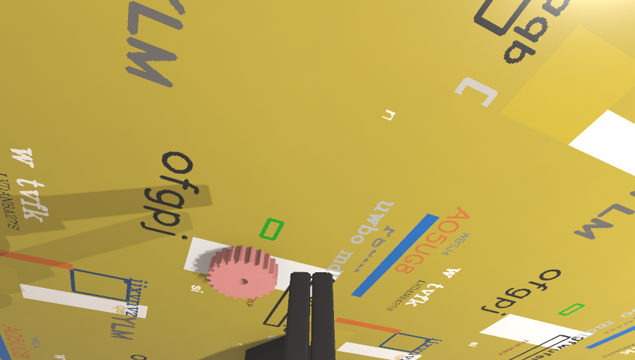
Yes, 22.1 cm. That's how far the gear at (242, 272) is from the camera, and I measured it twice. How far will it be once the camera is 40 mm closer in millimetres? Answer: 181
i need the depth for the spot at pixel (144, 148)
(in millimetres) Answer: 169
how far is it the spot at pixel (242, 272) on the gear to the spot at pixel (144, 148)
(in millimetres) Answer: 103
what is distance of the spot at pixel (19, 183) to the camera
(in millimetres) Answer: 182
